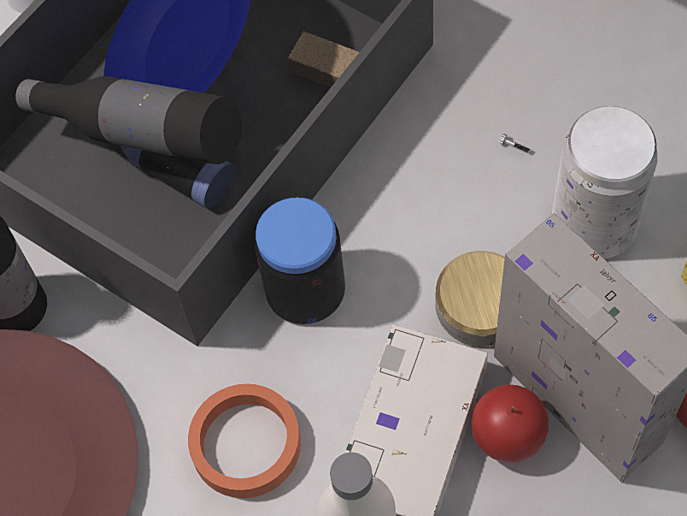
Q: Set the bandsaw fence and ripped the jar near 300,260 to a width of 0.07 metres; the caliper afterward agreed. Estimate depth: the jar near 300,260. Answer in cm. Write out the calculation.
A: True span = 7.0 cm (given)
Edge pixels: (259, 270), (341, 251)
Span in pixels = sqrt((341 - 259)^2 + (270 - 251)^2) = 84 px
Focal length: about 1420 px
Distance = focal length * true span / span in pixels = 1420 * 7.0 / 84 = 118.3 cm
